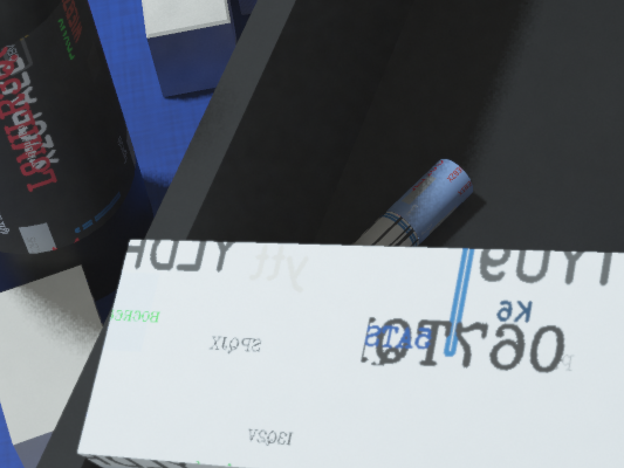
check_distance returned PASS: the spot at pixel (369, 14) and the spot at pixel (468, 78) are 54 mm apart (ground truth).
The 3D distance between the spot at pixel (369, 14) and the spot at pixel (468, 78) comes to 54 mm.
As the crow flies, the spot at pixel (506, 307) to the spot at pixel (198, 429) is 91 mm.
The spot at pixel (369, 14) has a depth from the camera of 706 mm.
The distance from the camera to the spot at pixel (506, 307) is 483 mm.
